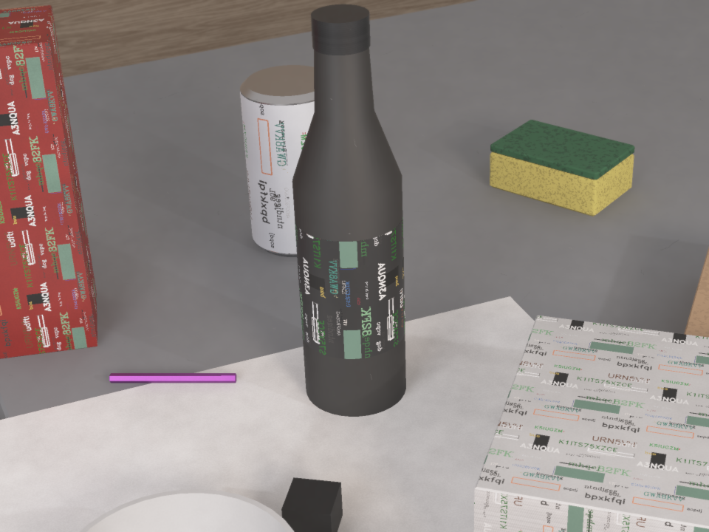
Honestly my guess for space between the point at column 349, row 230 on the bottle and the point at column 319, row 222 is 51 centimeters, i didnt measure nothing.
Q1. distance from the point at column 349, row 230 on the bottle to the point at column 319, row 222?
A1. 1.7 centimeters

